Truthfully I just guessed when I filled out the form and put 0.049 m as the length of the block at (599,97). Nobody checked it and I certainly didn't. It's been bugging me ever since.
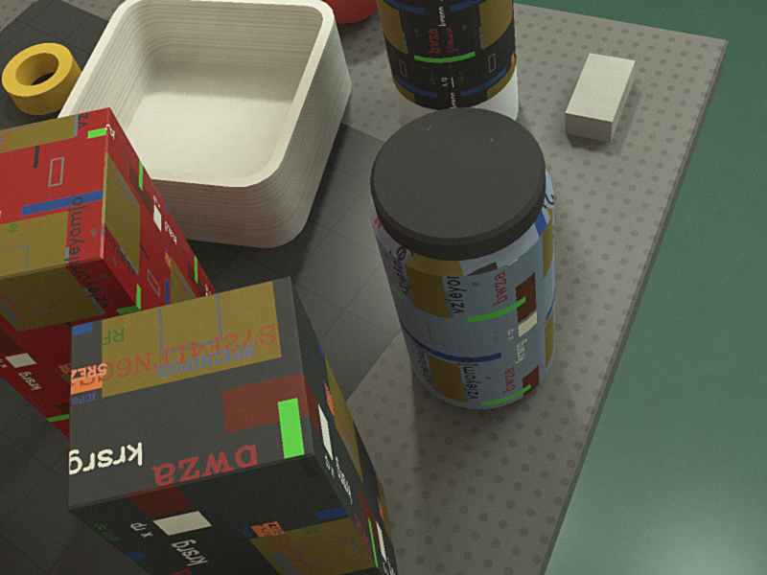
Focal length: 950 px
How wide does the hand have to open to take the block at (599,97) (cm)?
About 3.1 cm
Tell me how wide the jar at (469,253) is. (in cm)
About 7.5 cm
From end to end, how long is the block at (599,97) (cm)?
About 5.5 cm
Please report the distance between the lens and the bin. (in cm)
About 63.9 cm
